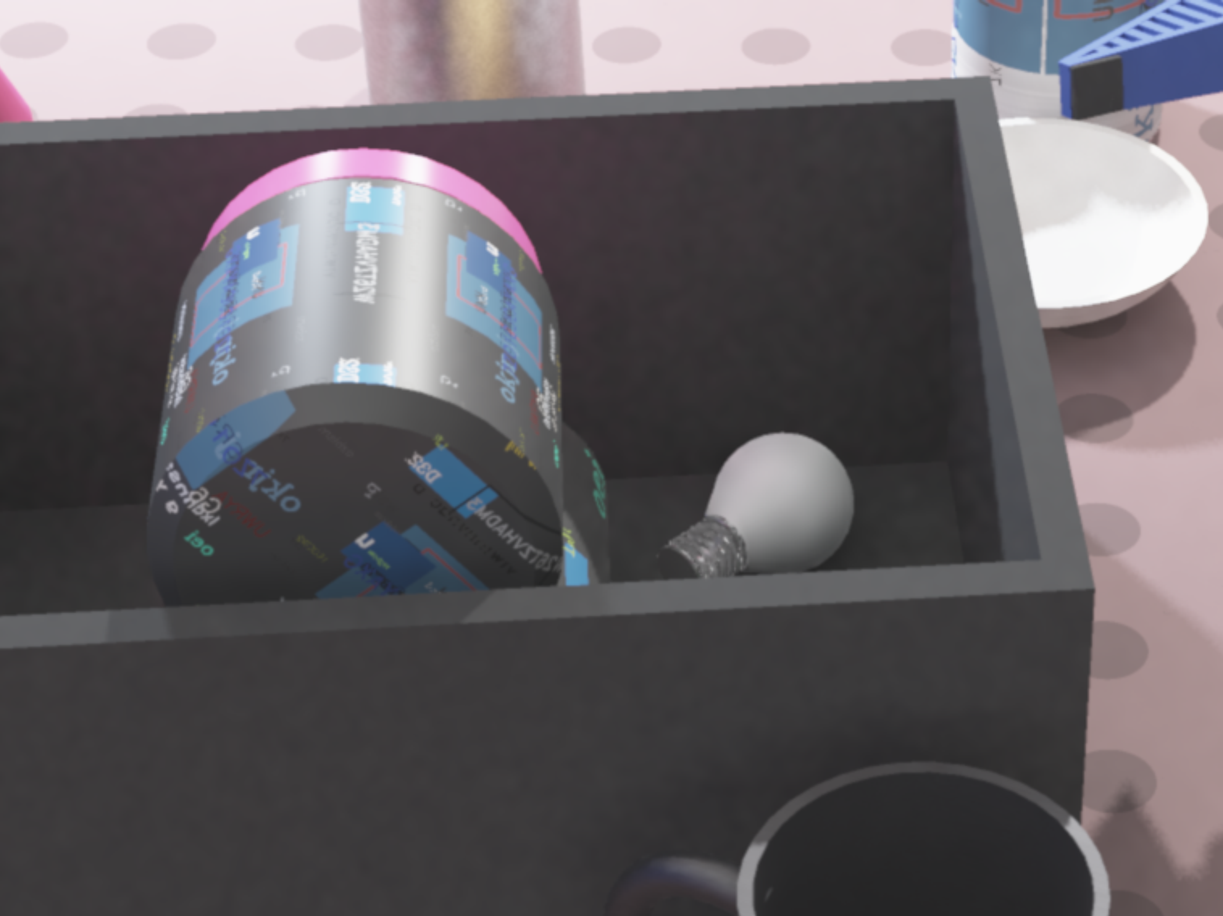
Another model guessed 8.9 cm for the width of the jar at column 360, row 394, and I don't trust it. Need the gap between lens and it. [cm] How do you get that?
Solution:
Real span ~ 8.6 cm
Endpoints: (166, 381), (558, 369)
Span in the image = sqrt((558 - 166)**2 + (381 - 369)**2) = 392 px
Focal length ~ 3330 px
Distance = focal length * real span / span in the image = 3330 * 8.6 / 392 = 73.1 cm
